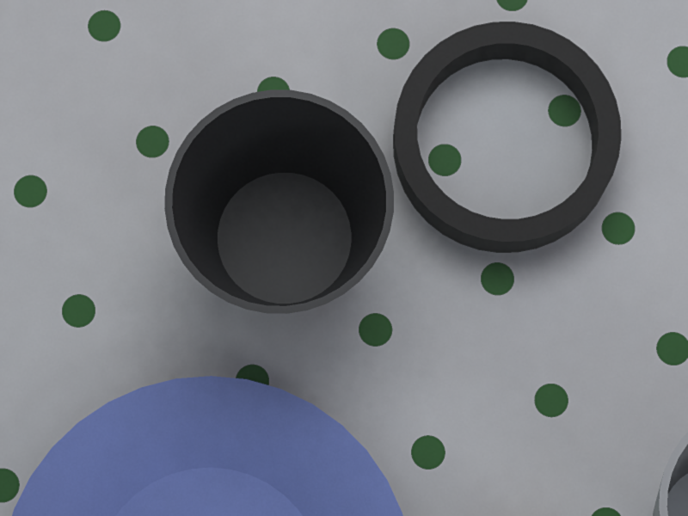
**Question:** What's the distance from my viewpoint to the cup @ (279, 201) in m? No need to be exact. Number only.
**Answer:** 0.89

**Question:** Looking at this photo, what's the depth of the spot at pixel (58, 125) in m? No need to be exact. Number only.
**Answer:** 0.9

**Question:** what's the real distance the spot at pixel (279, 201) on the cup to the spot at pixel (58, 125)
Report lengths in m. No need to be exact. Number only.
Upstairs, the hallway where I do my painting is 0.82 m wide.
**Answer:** 0.1

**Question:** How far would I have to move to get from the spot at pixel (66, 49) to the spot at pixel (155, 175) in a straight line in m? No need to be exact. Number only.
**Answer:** 0.07

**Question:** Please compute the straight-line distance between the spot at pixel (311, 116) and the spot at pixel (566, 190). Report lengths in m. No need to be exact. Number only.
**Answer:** 0.13

